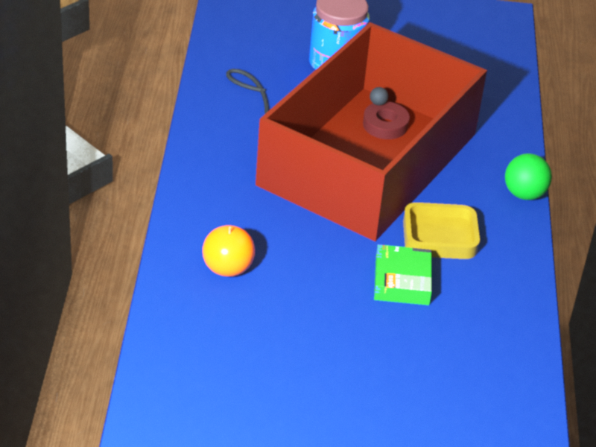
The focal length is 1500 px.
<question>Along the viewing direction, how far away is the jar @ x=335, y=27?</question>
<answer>Approximately 2.3 m</answer>
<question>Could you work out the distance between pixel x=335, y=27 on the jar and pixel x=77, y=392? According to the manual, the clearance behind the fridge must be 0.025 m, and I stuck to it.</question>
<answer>Approximately 0.95 m</answer>
